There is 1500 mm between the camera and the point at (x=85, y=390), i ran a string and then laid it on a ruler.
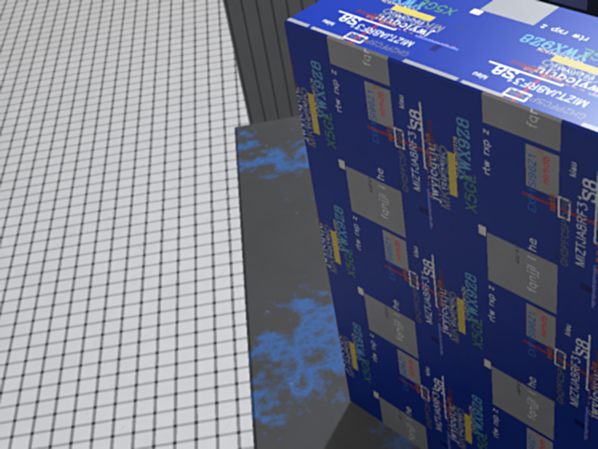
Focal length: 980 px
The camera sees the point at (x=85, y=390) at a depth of 1500 mm.
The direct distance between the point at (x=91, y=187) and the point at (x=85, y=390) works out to 539 mm.
